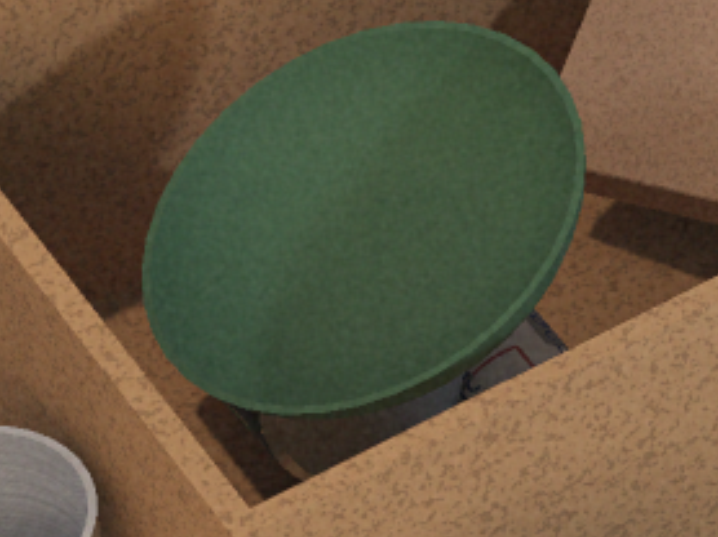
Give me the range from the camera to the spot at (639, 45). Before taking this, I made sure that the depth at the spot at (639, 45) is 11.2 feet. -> 11.2 feet.
